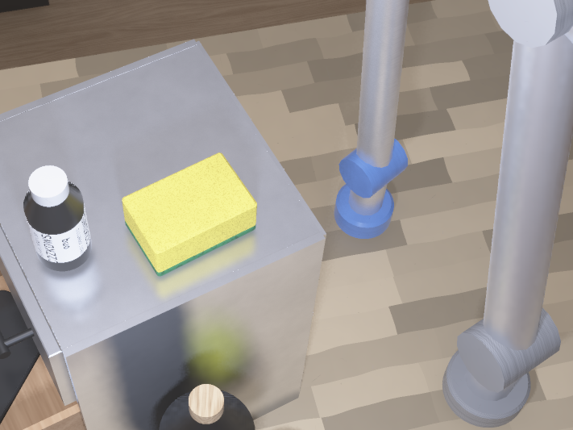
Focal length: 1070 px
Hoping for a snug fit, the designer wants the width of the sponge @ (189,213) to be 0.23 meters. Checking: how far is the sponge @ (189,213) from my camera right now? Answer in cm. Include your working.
Real size ≈ 7.2 cm
Edge pixels: (171, 174), (210, 251)
Size in pixels = √((210 - 171)² + (251 - 174)²) = 86 px
Depth = focal length × real size / size in pixels = 1070 × 7.2 / 86 = 89.6 cm
